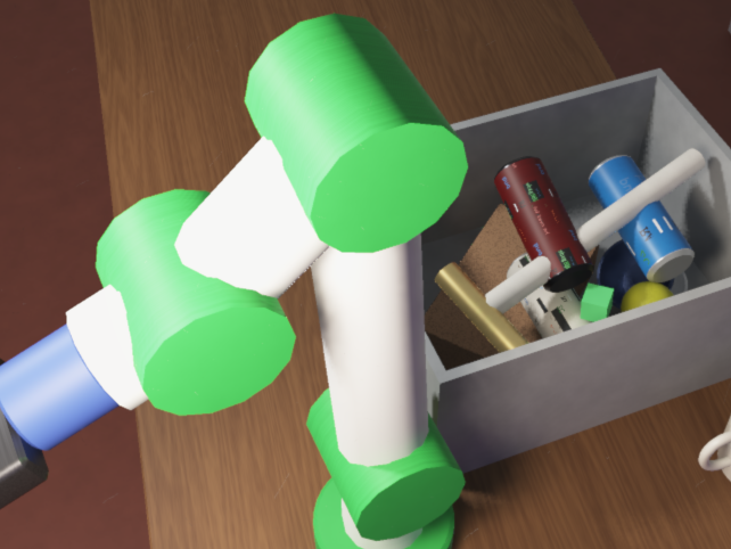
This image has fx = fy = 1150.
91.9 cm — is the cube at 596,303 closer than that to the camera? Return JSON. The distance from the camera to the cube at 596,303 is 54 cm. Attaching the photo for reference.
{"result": true}

